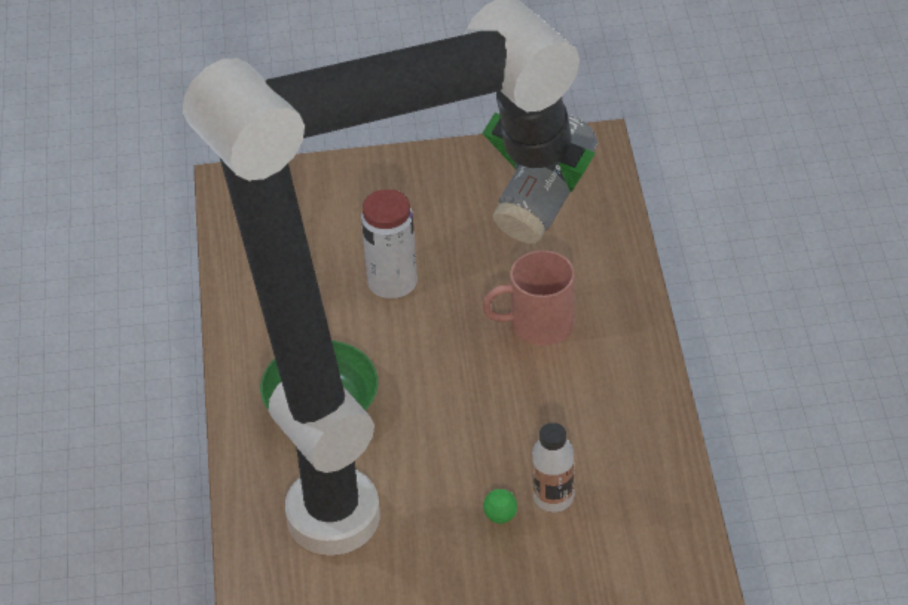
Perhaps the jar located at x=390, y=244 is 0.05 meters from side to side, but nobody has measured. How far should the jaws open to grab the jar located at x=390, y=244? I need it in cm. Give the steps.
Distance from the camera: about 285.5 cm
Edges: (365, 245), (414, 241)
Span in the image = sqrt((414 - 365)^2 + (245 - 241)^2) = 49 px
Focal length: about 2310 px
True span = distance from the camera * span in the image / focal length = 285.5 * 49 / 2310 = 6.1 cm
